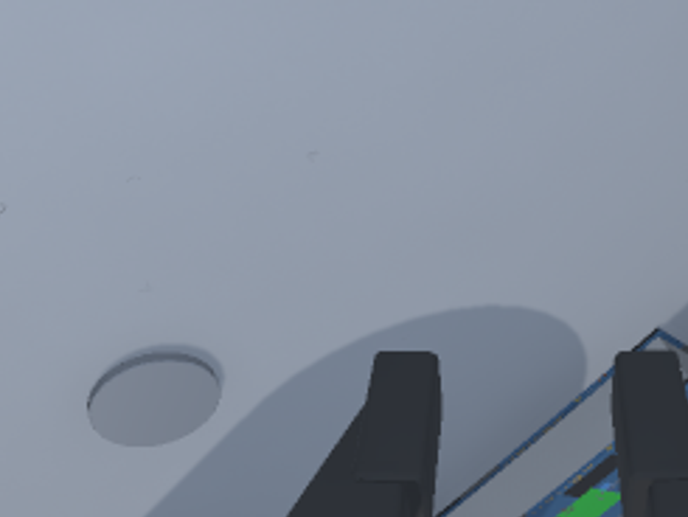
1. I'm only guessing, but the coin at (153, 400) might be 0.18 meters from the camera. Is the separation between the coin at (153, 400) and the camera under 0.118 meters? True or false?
False.
